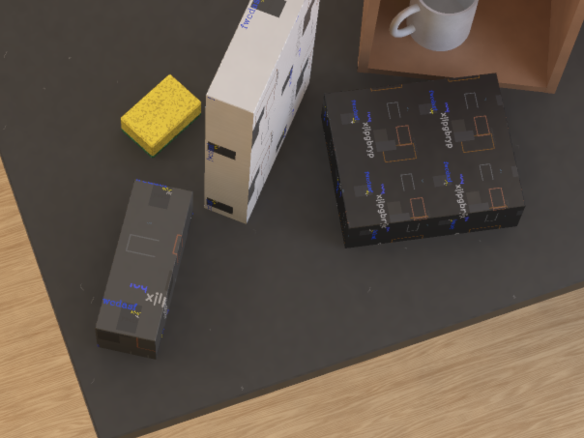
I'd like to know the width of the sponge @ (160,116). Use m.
Approximately 0.06 meters
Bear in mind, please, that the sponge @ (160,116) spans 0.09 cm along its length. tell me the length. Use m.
It looks closer to 0.09 meters, so I'd double-check that 0.09 cm.
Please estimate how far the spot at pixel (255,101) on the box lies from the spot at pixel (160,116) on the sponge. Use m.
Approximately 0.31 meters
